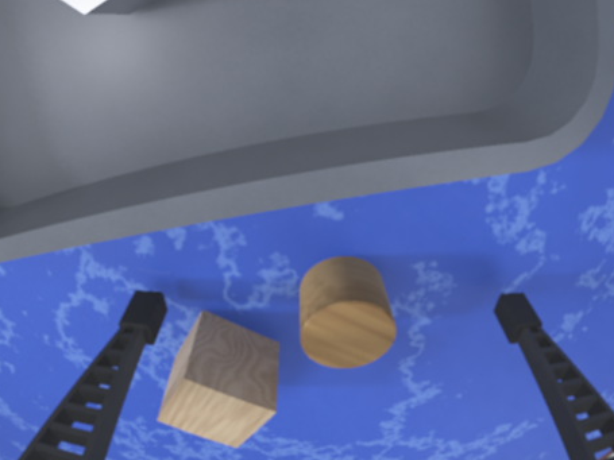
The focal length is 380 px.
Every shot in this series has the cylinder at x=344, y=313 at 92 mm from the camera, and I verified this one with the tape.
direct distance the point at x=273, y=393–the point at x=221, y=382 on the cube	17 mm.
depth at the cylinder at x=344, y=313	92 mm.
